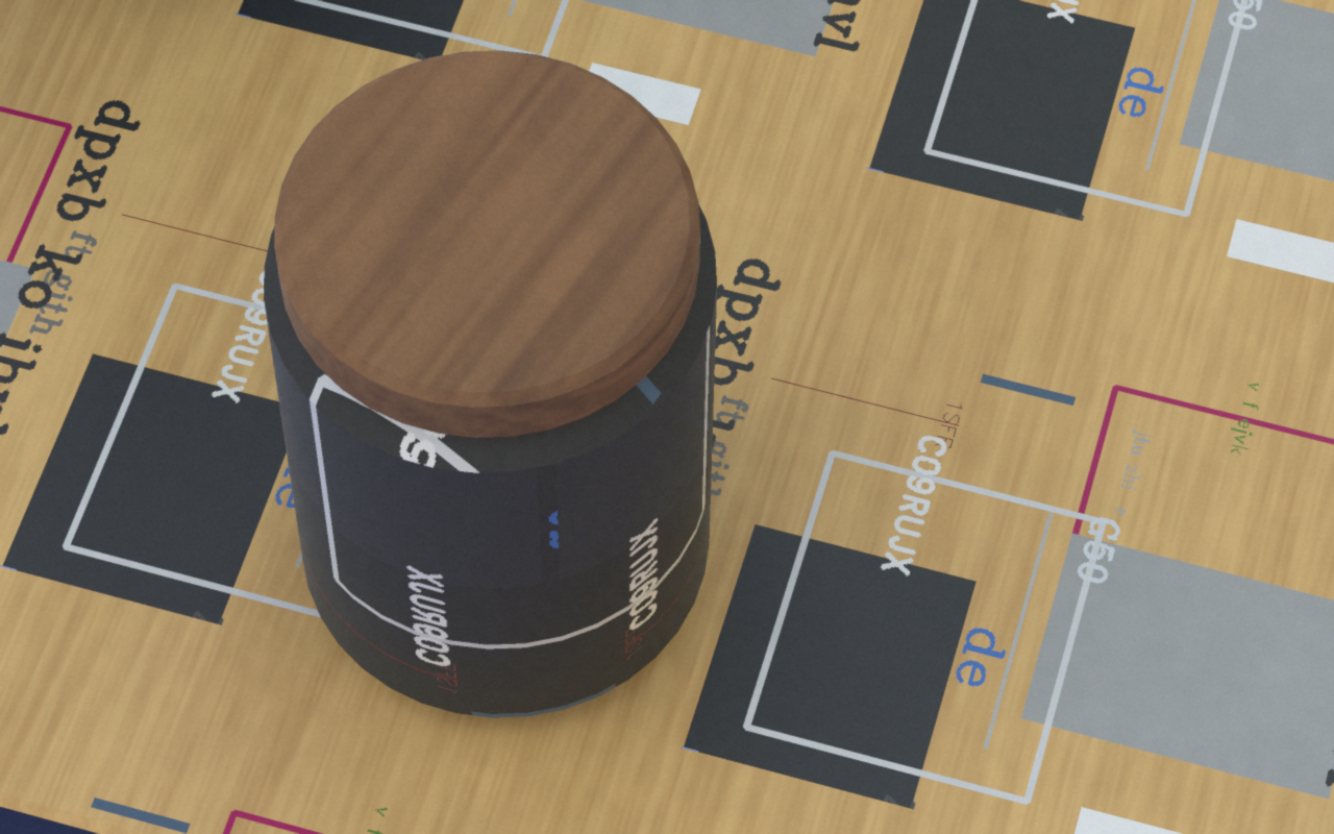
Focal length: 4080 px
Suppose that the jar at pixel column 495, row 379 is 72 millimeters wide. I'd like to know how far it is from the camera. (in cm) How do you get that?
Physical size: about 7.2 cm, as given
Edges: (276, 384), (713, 384)
Size in pixels = 713 - 276 = 437 px
Distance = focal length * physical size / size in pixels = 4080 * 7.2 / 437 = 67.2 cm
